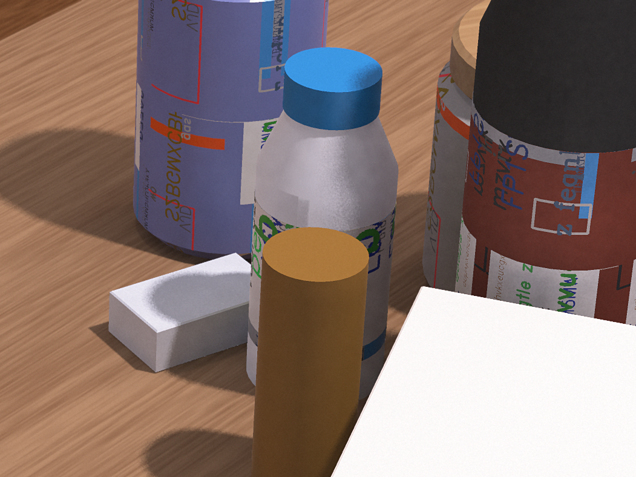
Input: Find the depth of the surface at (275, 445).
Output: approximately 872 mm
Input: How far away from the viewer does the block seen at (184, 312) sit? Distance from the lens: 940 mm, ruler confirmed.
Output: 940 mm
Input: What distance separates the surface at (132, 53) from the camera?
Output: approximately 1132 mm
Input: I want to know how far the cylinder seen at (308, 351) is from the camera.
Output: approximately 851 mm
